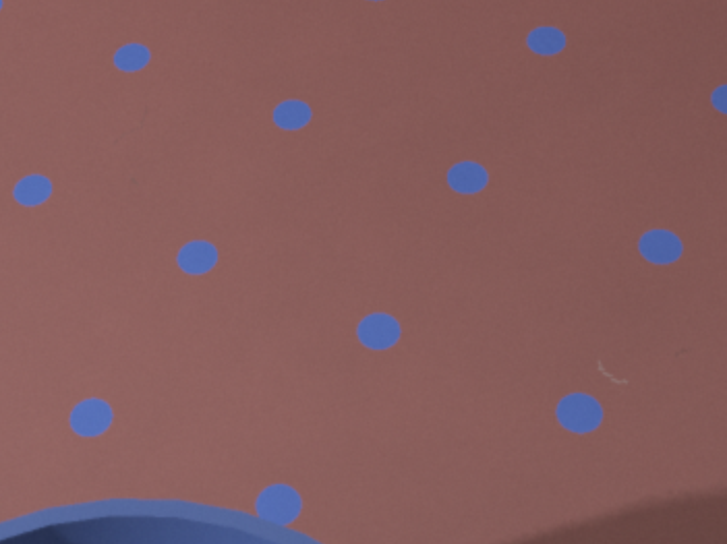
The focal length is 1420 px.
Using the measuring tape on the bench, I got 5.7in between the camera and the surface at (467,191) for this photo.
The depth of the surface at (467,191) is 5.7in.
